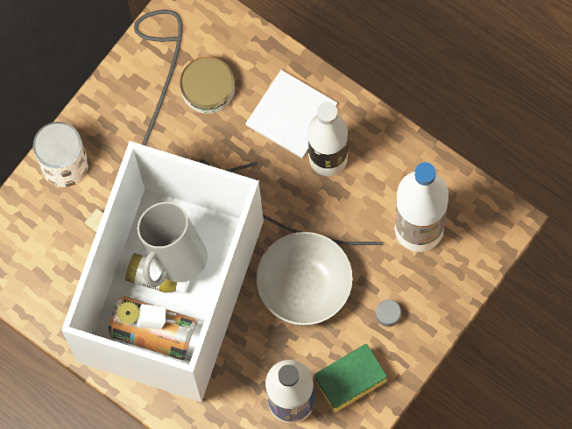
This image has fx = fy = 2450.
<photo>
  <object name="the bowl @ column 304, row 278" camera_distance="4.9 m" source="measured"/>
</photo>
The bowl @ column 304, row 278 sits 4.9 m from the camera.
